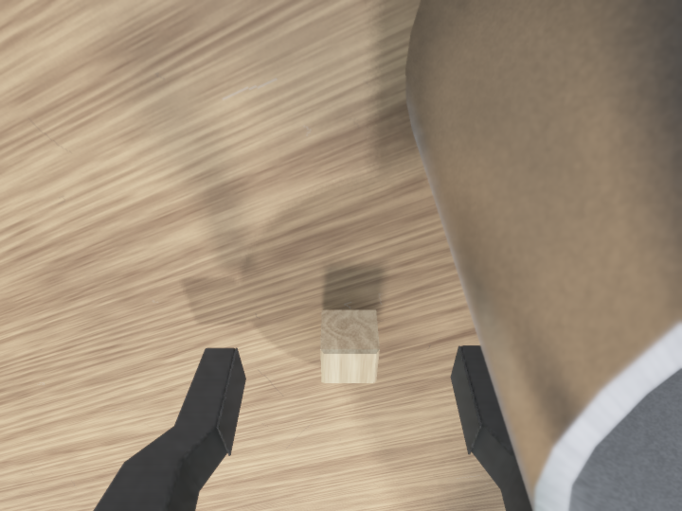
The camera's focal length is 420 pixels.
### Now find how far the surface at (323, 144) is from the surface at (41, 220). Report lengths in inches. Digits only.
3.6

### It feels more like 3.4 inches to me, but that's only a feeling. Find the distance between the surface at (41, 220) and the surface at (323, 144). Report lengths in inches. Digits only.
3.6

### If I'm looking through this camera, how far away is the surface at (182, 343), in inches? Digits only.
6.6

